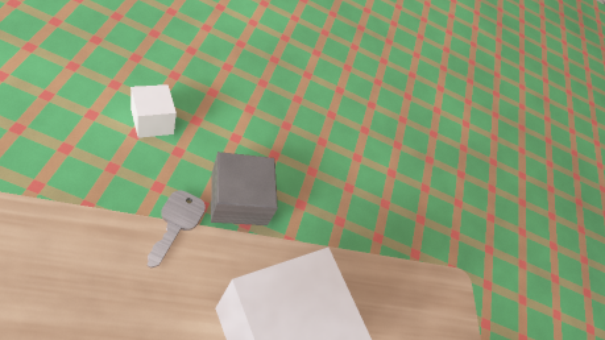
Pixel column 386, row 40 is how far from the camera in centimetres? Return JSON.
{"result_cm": 43.6}
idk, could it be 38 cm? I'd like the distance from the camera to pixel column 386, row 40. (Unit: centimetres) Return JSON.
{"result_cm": 43.6}
